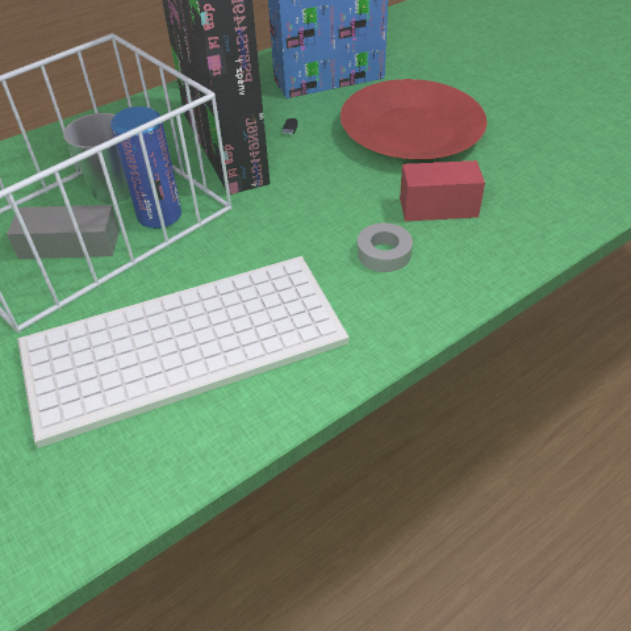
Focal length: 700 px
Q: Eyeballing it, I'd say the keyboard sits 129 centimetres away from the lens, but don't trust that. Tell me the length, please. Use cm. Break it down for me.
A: Distance ≈ 68.7 cm
Edge pixels: (26, 393), (323, 294)
Span in the image = √((323 − 26)² + (393 − 294)²) = 313 px
True span = distance × span in the image / focal length = 68.7 × 313 / 700 = 30.7 cm
